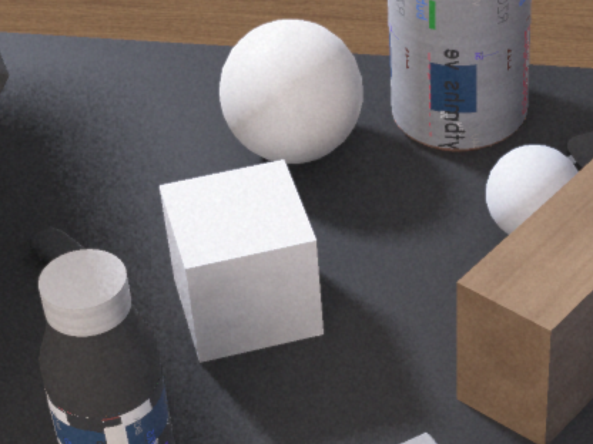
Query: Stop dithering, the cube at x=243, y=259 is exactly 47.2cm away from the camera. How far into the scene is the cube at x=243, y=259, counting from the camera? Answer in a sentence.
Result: It's 47.2cm.
